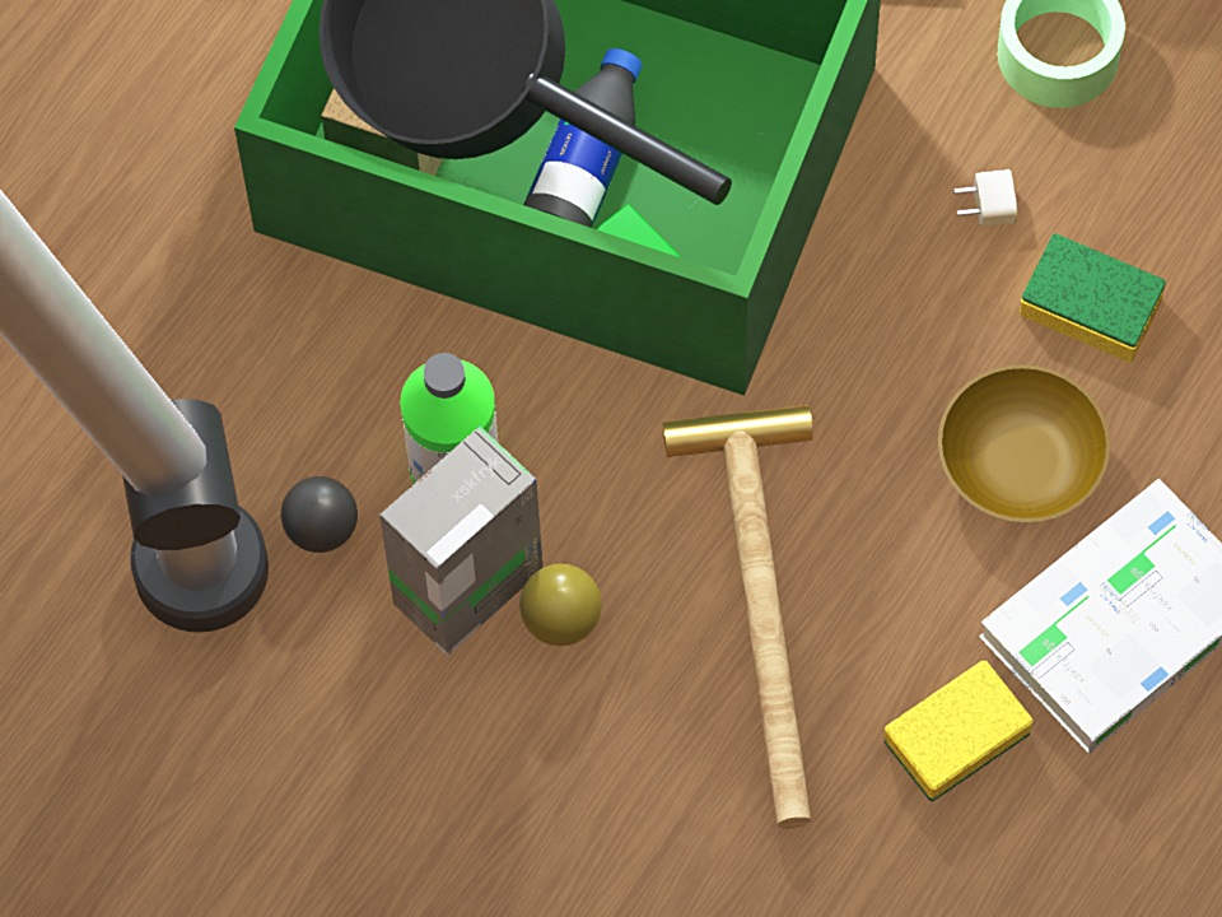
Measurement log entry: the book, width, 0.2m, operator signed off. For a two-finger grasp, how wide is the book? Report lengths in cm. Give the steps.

Physical size = 20.0 cm (as stated)
Answer: 20.0 cm
